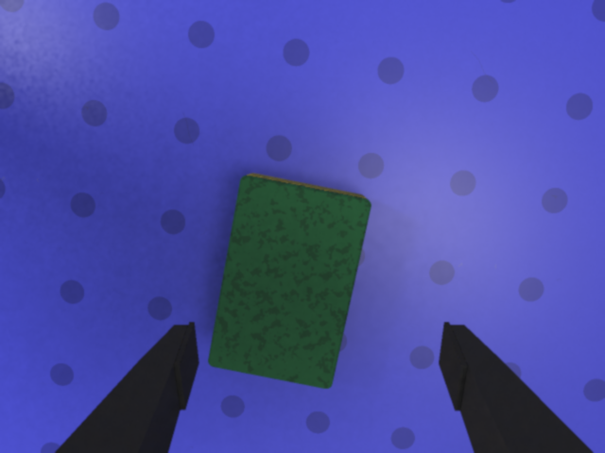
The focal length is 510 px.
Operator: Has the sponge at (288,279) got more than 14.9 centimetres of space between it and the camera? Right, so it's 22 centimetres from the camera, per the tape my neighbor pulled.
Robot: yes
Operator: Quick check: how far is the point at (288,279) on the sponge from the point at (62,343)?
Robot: 12.5 centimetres
